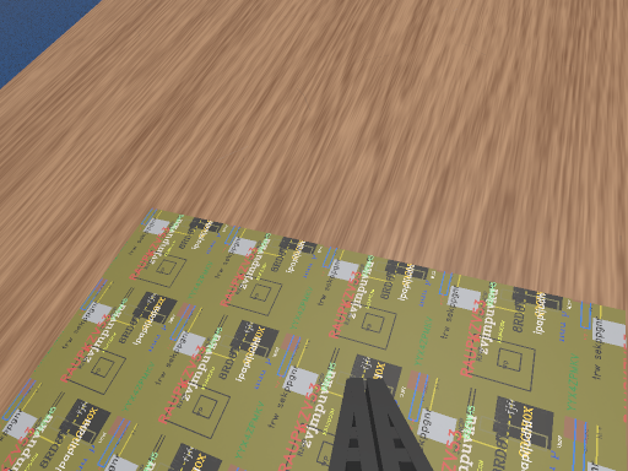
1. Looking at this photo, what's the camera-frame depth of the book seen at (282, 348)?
175 mm
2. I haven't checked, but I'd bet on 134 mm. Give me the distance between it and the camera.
175 mm
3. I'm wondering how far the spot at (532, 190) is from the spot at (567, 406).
105 mm
